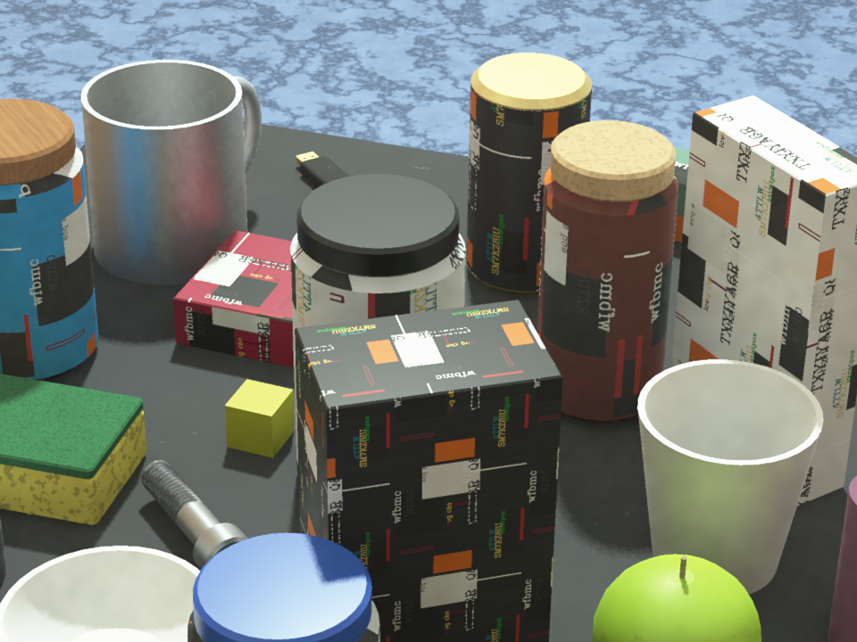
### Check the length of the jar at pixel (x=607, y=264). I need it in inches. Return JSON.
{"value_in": 6.1}

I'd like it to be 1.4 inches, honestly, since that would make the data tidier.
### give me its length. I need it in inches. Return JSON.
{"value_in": 6.1}

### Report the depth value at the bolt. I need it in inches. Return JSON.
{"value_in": 38.1}

